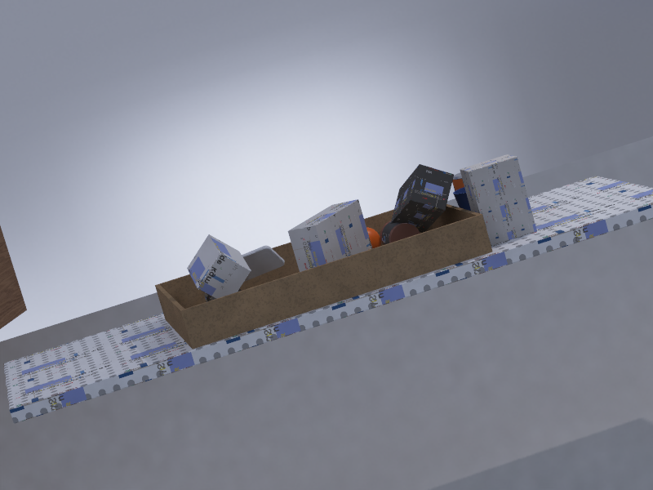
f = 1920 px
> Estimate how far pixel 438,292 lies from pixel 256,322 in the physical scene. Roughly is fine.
About 3 meters.
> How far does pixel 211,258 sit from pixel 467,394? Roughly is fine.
About 1.6 meters.
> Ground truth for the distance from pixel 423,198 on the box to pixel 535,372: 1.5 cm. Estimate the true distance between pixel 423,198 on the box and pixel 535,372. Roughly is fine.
Roughly 1.5 meters. The 1.5 cm figure must have the wrong number or unit.
